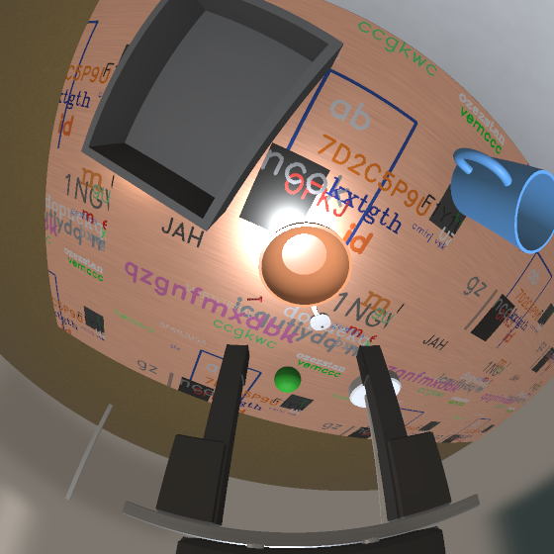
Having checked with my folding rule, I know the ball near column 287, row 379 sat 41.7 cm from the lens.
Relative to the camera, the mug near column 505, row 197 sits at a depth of 17.2 cm.
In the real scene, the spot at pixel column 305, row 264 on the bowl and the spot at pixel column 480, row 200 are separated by 24.8 cm, point to point.
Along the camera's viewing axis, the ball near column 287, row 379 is 41.7 cm out.
